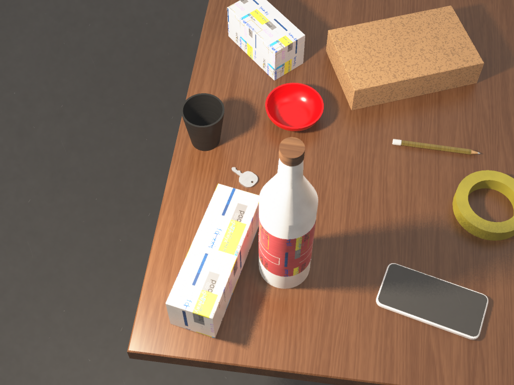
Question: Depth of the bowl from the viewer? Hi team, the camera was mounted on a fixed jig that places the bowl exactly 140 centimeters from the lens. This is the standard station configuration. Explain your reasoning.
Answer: Depth: about 140.0 cm (as stated)
Answer: 140.0 cm
